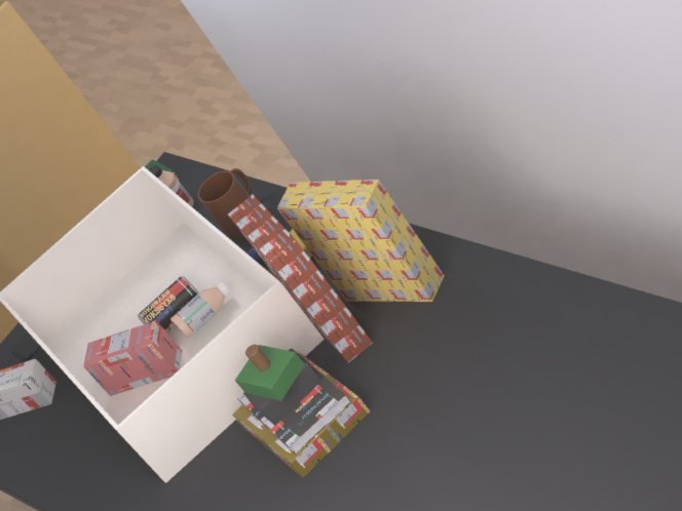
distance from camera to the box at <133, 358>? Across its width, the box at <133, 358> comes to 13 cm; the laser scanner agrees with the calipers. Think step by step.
Physical span ≈ 13.0 cm (given)
Opposite edges: (123, 332), (141, 385)
Span in the image = √((141 - 123)² + (385 - 332)²) = 56 px
Focal length ≈ 1960 px
Distance from the camera = focal length · physical span / span in the image = 1960 · 13.0 / 56 = 455.0 cm
